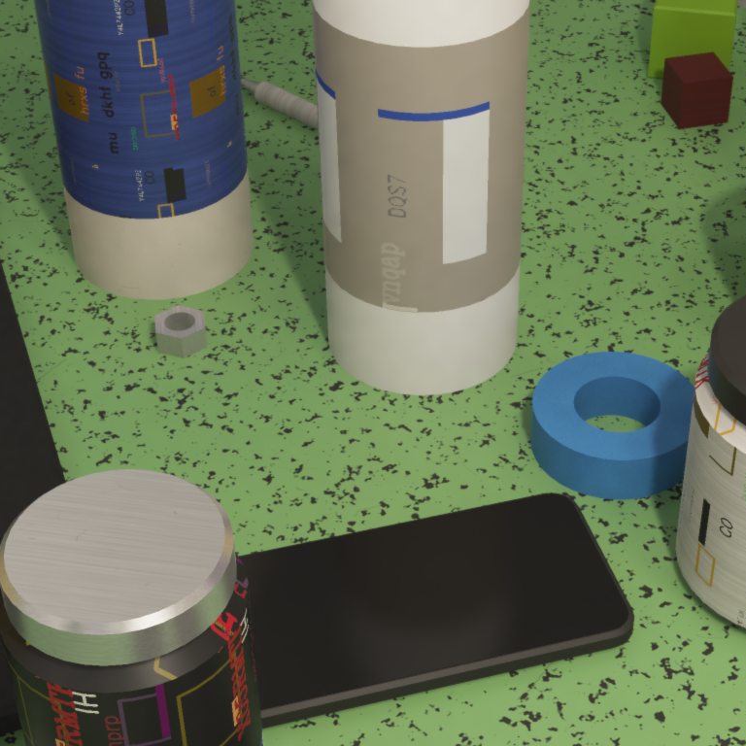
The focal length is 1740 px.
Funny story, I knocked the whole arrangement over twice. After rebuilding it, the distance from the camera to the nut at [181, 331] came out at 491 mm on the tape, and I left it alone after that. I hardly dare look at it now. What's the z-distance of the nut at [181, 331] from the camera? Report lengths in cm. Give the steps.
Depth = 49.1 cm (as stated)
So the depth is 49.1 cm.
